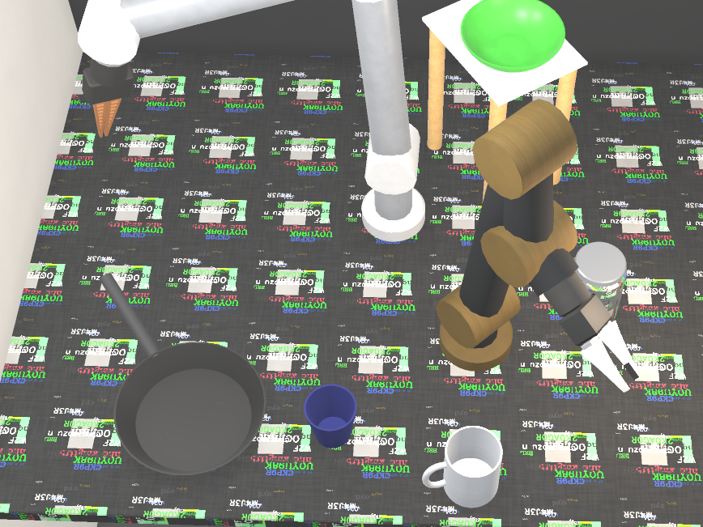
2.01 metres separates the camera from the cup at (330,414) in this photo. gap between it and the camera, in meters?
2.01 metres
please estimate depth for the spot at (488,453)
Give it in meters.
approx. 1.93 metres
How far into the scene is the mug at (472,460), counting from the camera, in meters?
approx. 1.96 metres
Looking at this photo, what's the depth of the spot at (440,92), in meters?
approx. 2.21 metres
